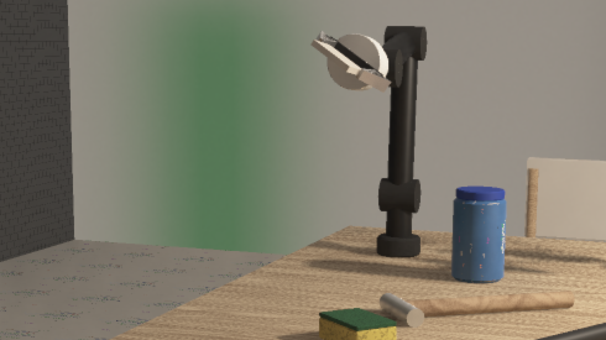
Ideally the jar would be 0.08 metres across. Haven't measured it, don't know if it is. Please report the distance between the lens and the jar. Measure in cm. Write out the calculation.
True span: about 8.5 cm
Edges: (453, 234), (505, 235)
Span in the image = sqrt((505 - 453)^2 + (235 - 234)^2) = 52 px
Focal length: about 1250 px
Distance = focal length * true span / span in the image = 1250 * 8.5 / 52 = 204.3 cm
